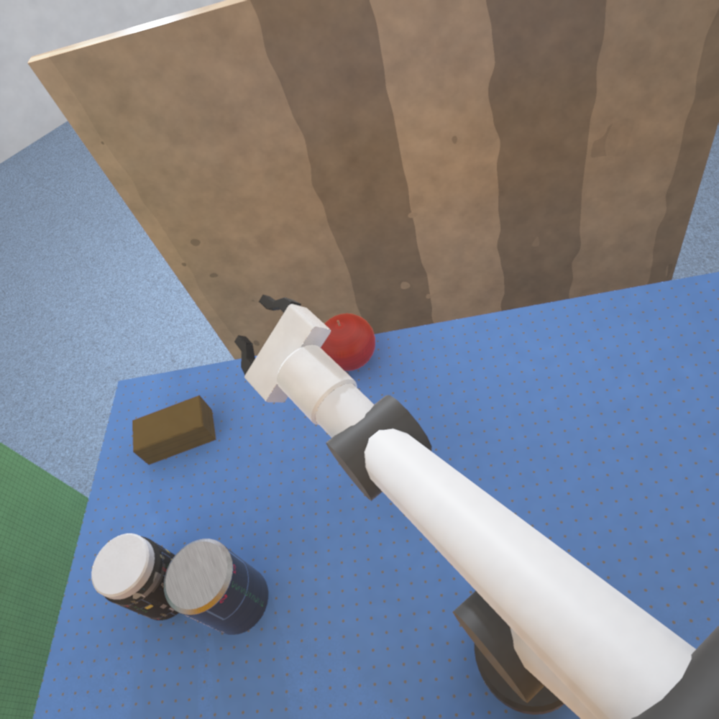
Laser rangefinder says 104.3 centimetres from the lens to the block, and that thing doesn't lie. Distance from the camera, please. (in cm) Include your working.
Distance from the camera ≈ 104.3 cm (as stated)
Answer: 104.3 cm
